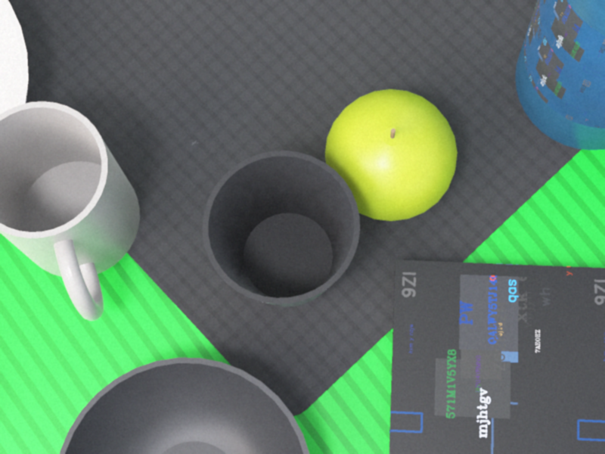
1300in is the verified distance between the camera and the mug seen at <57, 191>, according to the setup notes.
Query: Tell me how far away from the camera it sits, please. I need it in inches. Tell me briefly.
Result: It looks closer to 29in, so I'd double-check that 1300in.
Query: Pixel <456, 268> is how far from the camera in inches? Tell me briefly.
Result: Roughly 28in from the viewpoint.
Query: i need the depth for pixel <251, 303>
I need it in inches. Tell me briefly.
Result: Estimated at 28in.
